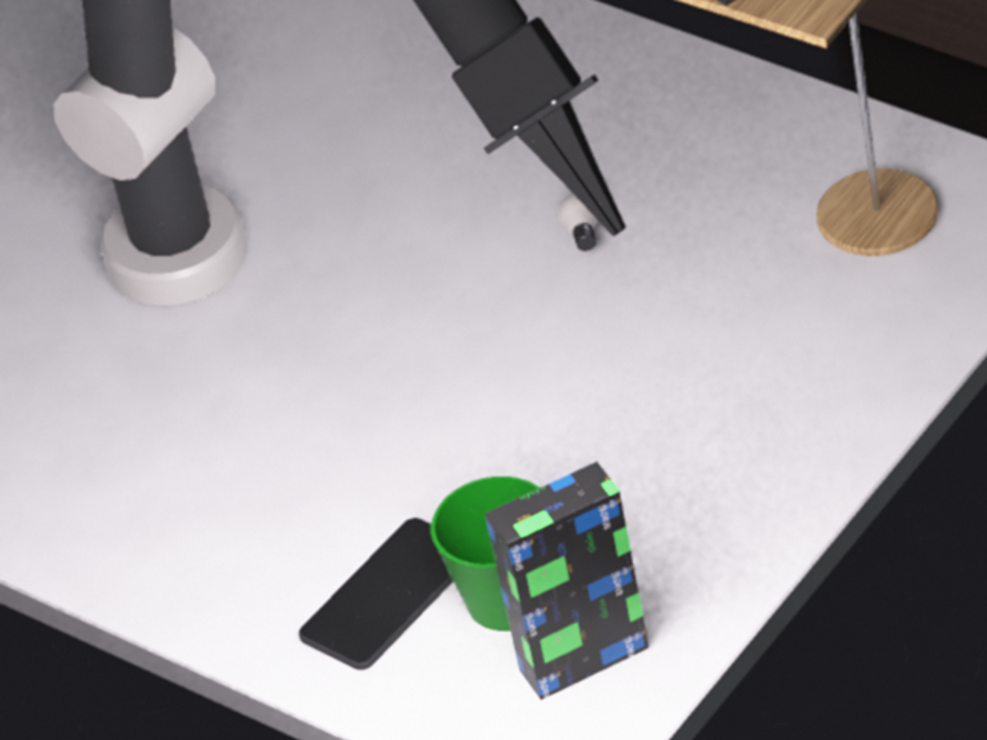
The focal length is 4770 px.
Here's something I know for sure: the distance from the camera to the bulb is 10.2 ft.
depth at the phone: 9.5 ft
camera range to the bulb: 10.2 ft
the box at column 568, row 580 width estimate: 0.3 ft
